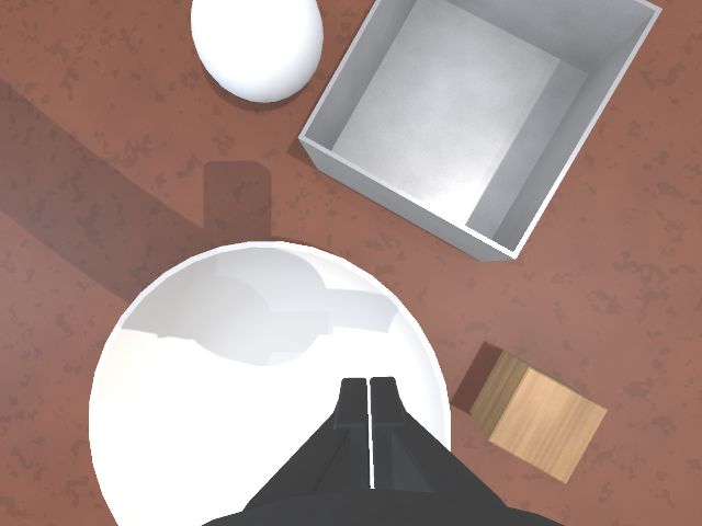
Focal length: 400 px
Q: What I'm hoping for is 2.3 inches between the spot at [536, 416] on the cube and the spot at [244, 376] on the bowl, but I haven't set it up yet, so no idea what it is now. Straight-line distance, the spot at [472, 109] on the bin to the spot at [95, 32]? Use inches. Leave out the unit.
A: 9.4
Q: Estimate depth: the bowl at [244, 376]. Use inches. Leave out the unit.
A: 9.3
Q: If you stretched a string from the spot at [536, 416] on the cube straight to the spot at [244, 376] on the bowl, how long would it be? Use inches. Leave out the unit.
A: 6.3
